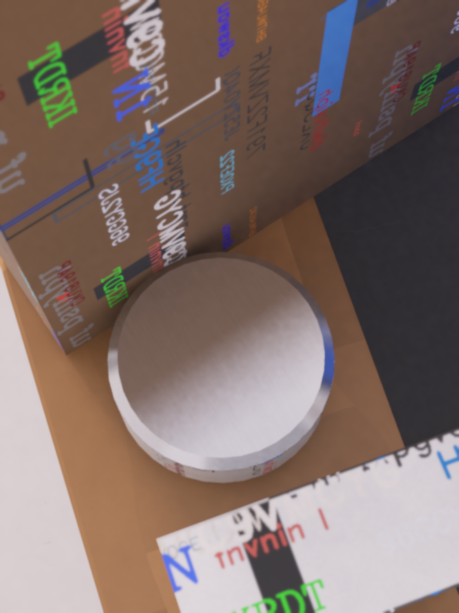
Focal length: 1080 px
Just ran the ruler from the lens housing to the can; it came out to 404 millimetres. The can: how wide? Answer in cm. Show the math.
Distance = 40.4 cm (from the question)
Endpoints: (120, 414), (325, 318)
Span in pixels = √((325 - 120)² + (414 - 318)²) = 226 px
Actual span = distance · span in pixels / focal length = 40.4 · 226 / 1080 = 8.5 cm
